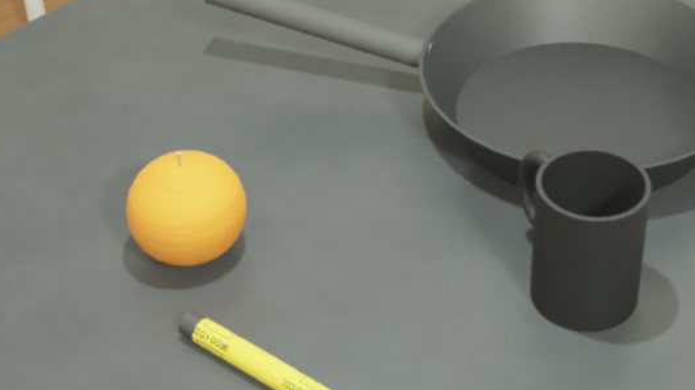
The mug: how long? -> About 110mm
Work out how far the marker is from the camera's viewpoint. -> About 761mm
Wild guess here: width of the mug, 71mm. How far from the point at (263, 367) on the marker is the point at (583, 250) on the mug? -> About 194mm
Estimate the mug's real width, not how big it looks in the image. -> About 66mm
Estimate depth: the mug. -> About 770mm
